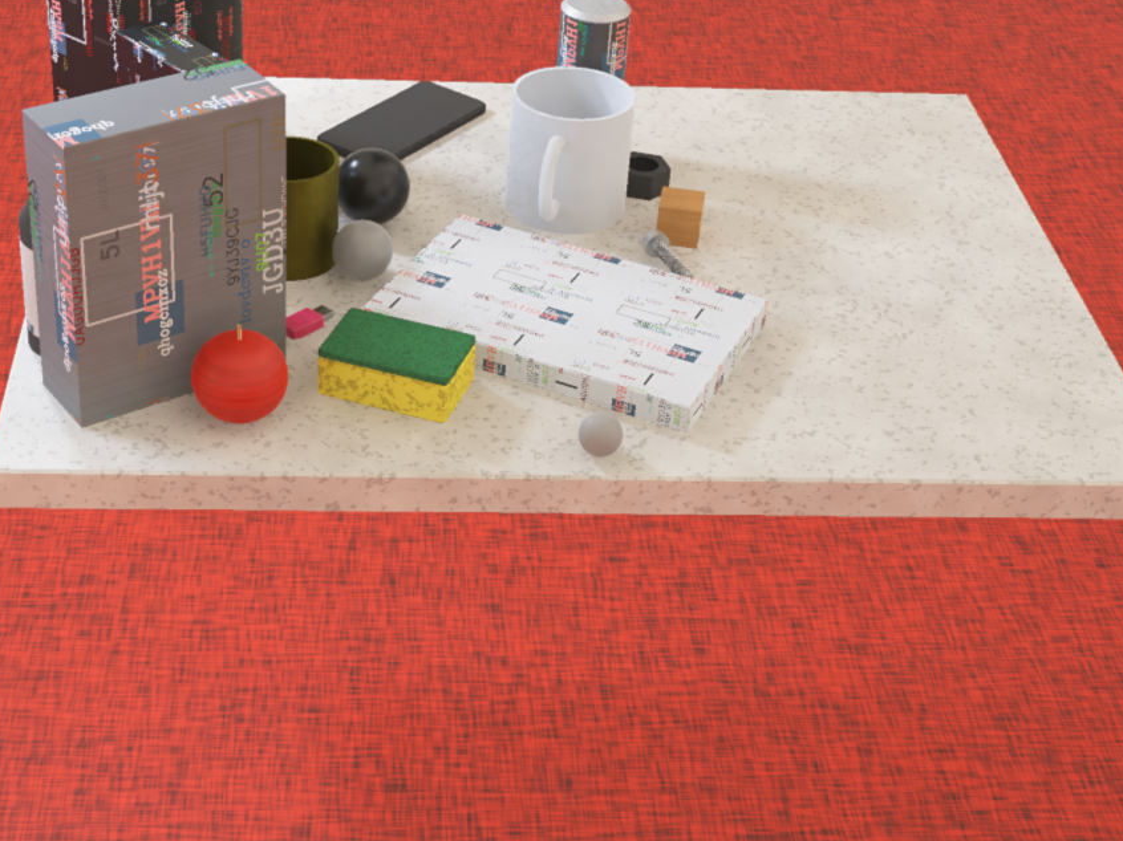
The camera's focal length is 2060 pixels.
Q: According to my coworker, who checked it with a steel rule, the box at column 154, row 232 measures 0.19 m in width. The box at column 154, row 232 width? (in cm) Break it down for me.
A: Real size: about 19.0 cm (as stated)
So the width is 19.0 cm.
